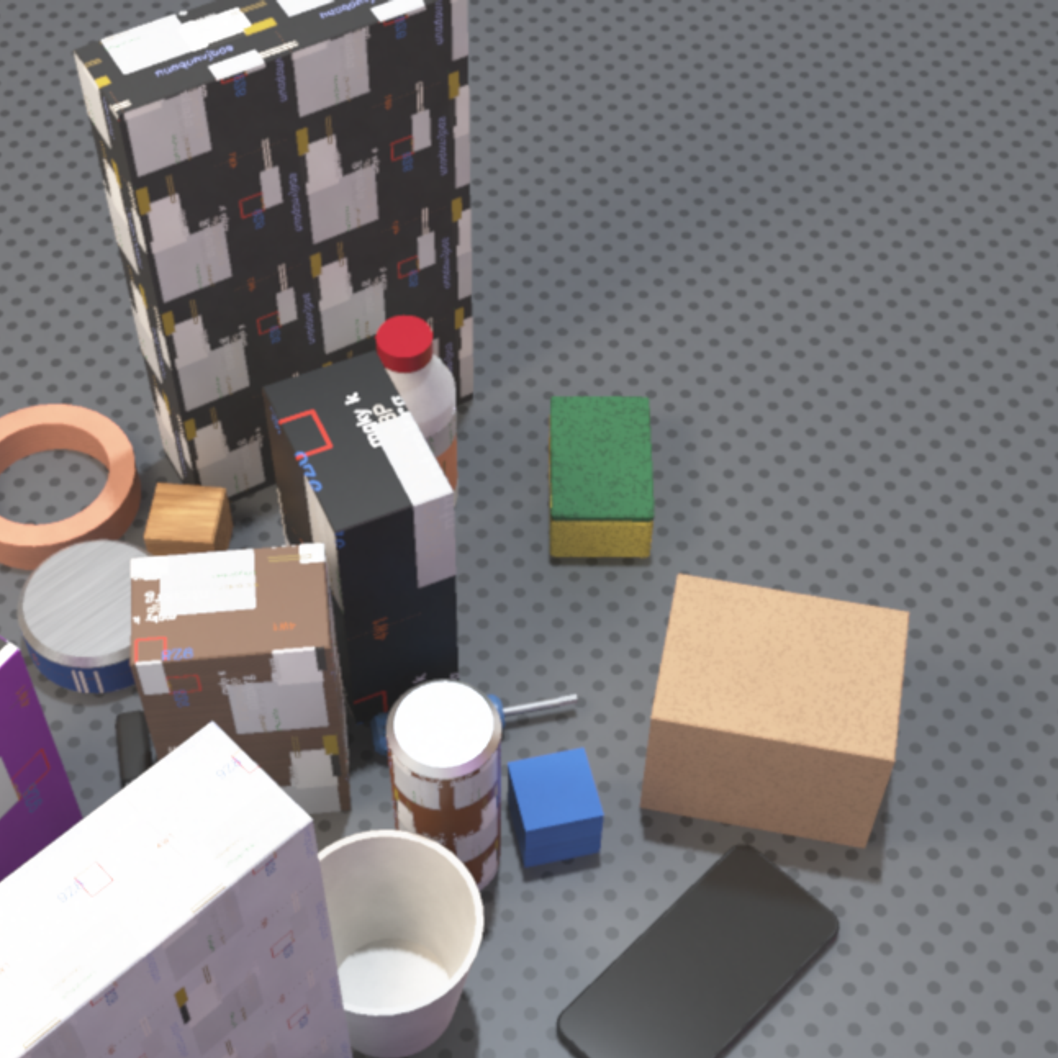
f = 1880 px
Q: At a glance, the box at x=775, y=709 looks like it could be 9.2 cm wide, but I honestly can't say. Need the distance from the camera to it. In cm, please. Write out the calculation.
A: Real size: about 11.7 cm
Edge pixels: (658, 688), (896, 732)
Size in the image = sqrt((896 - 658)^2 + (732 - 688)^2) = 242 px
Depth = focal length * real size / size in the image = 1880 * 11.7 / 242 = 90.9 cm
